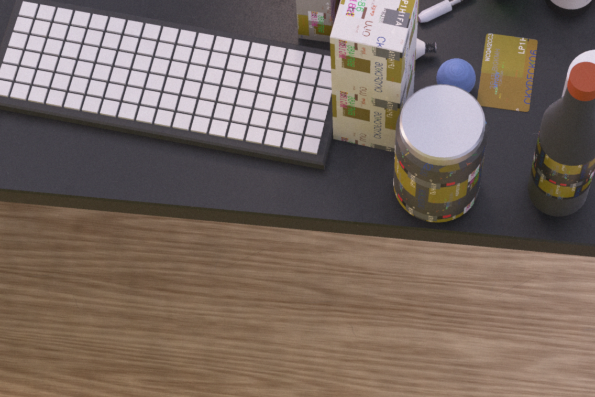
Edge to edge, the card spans 0.05 m.
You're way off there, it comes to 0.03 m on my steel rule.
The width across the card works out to 0.03 m.
